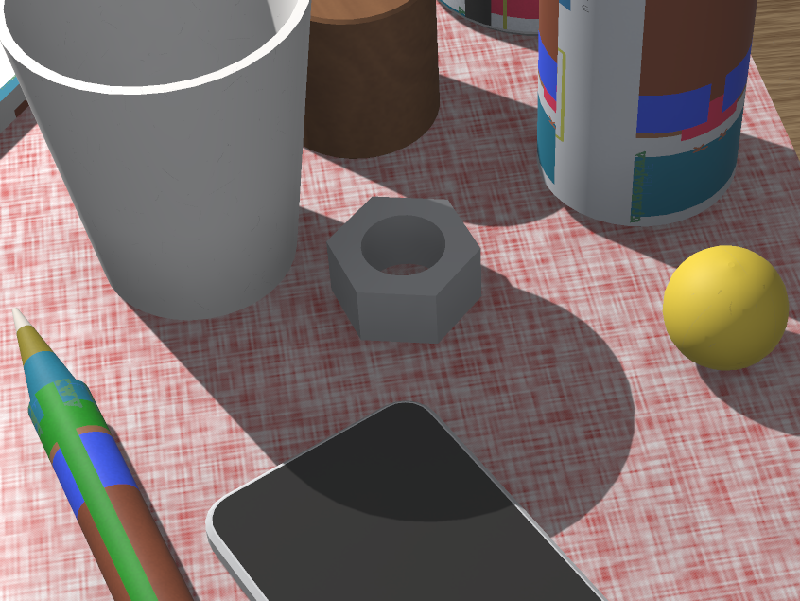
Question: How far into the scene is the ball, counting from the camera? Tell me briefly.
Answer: I'd say 47.7 centimeters.

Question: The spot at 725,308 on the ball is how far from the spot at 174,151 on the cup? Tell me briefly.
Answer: Roughly 15.1 centimeters in a straight line.

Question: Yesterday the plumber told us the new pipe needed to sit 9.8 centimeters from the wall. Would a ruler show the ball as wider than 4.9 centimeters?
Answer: no

